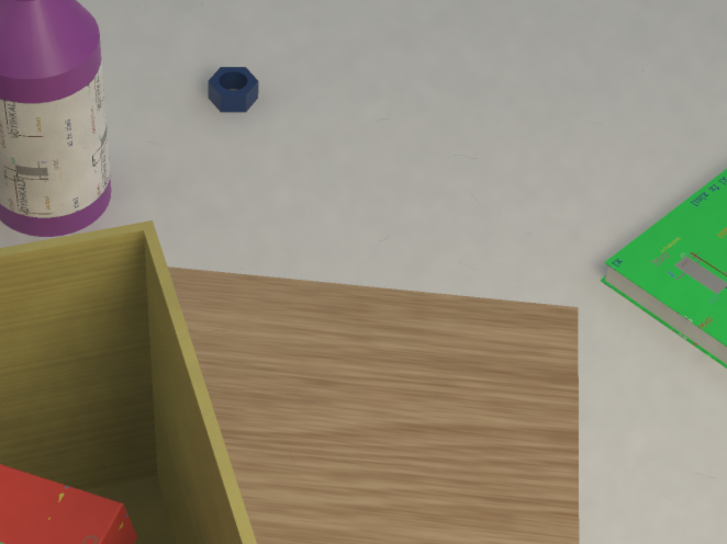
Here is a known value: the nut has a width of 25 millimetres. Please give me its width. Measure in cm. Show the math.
Actual size = 2.5 cm (your figure)
There's nothing to calculate: the width is 2.5 cm.
